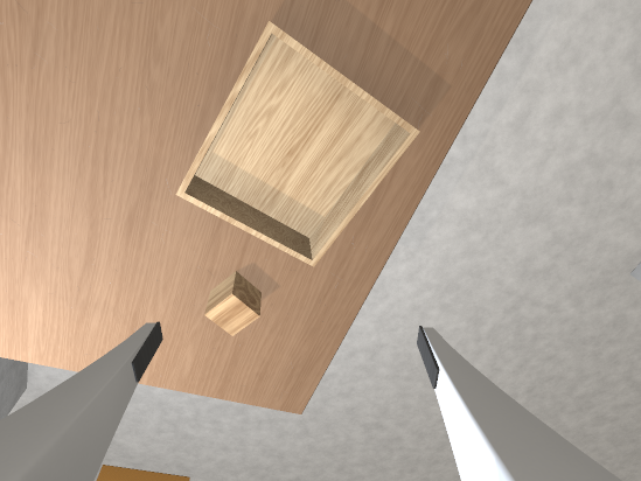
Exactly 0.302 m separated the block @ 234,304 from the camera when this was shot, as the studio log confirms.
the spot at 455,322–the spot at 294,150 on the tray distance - 1.085 m
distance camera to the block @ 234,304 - 0.302 m
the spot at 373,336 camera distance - 1.207 m
